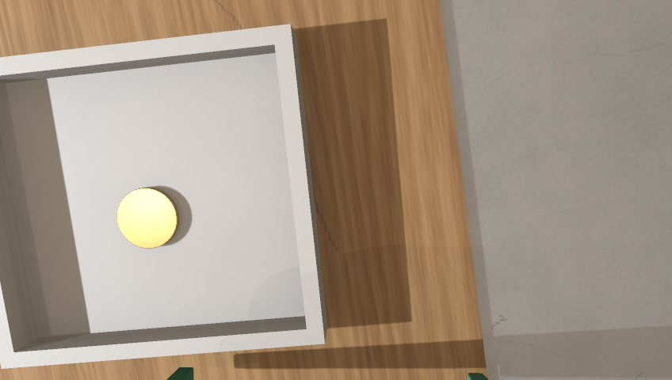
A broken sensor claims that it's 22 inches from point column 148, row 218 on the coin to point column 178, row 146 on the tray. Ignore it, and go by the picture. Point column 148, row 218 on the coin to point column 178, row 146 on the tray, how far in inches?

Going straight from point column 148, row 218 on the coin to point column 178, row 146 on the tray covers 0.9 inches.

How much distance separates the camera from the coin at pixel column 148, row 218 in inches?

In camera coordinates, the coin at pixel column 148, row 218 has a depth of 4.9 inches.

